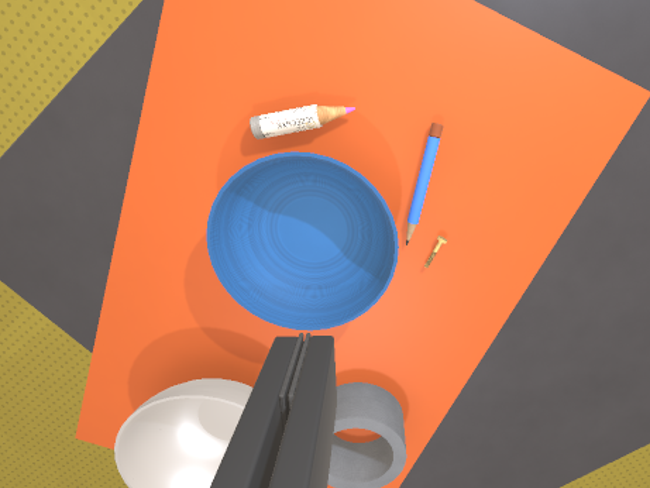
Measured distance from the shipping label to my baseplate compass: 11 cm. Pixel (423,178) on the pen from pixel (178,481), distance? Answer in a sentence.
The 3D distance between pixel (423,178) on the pen and pixel (178,481) comes to 42.2 cm.

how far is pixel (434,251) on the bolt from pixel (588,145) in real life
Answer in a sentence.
Measured point to point, pixel (434,251) on the bolt and pixel (588,145) are 16 cm apart.

